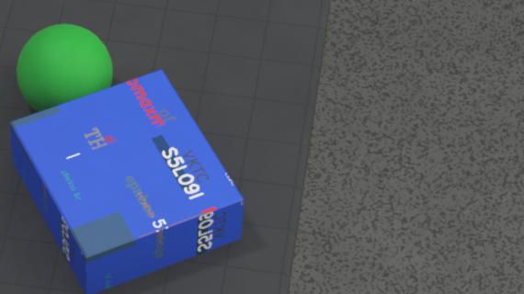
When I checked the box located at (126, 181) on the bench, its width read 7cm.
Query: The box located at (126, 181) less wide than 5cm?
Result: No.
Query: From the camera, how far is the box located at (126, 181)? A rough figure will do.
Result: Around 80cm.
